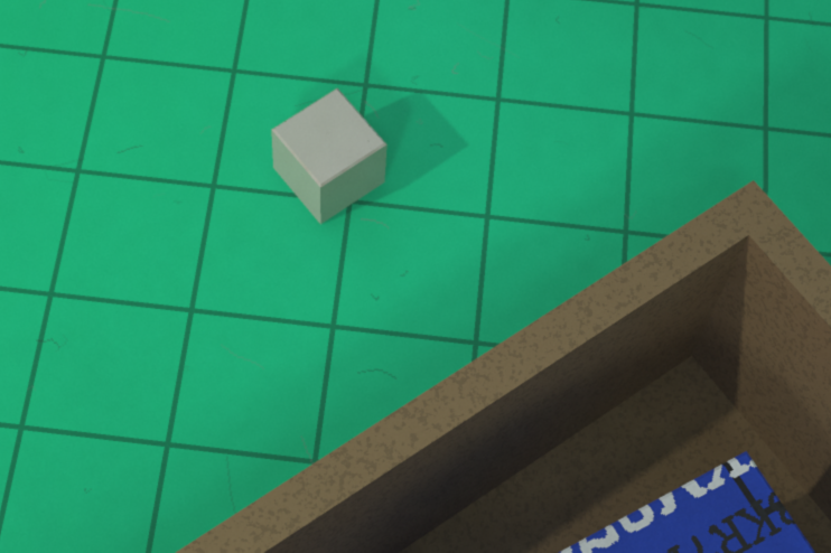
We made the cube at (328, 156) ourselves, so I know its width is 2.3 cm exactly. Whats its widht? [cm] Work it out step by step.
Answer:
Actual size ≈ 2.3 cm (from the question)
Answer: 2.3 cm
